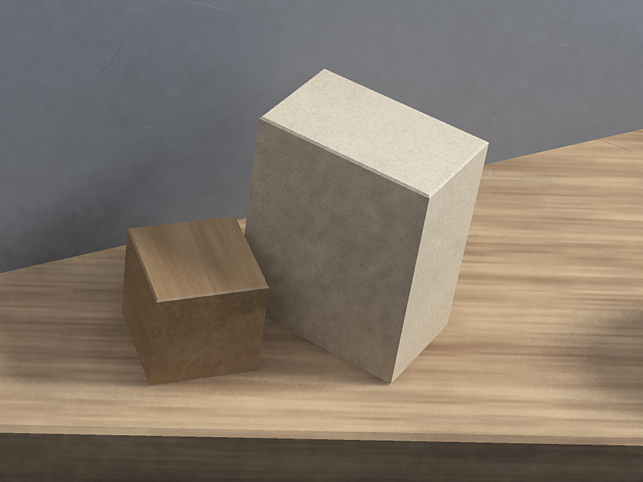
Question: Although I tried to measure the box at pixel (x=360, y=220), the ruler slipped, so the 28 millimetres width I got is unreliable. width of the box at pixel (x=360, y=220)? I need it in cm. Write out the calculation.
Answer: Depth ≈ 62.2 cm
Edge pixels: (252, 178), (459, 271)
Size in pixels = √((459 − 252)² + (271 − 178)²) = 227 px
Focal length ≈ 1720 px
Actual size = depth × size in pixels / focal length = 62.2 × 227 / 1720 = 8.2 cm
